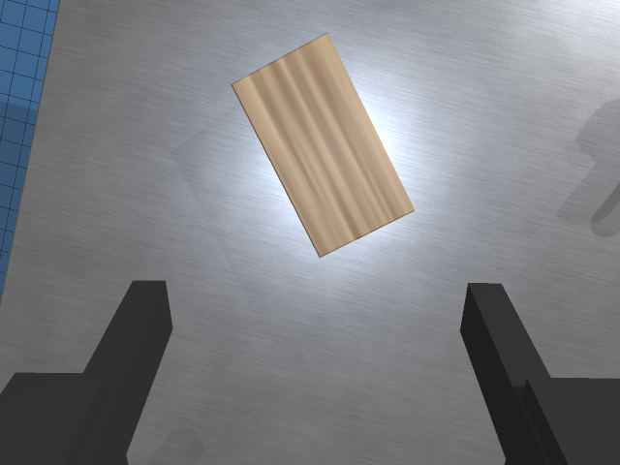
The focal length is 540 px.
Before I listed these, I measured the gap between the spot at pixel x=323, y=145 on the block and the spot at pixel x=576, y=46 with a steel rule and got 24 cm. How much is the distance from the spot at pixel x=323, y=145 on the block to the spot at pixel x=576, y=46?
24 cm
